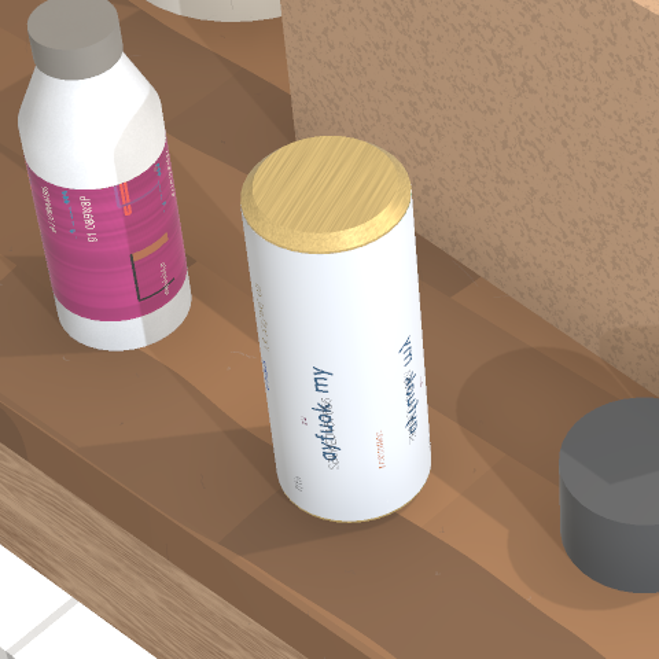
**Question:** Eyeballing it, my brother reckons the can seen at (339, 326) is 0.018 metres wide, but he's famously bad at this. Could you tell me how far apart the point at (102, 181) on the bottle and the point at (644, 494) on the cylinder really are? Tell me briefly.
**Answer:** About 0.214 metres.

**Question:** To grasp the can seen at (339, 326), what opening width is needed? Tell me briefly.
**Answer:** It measures about 0.052 metres.

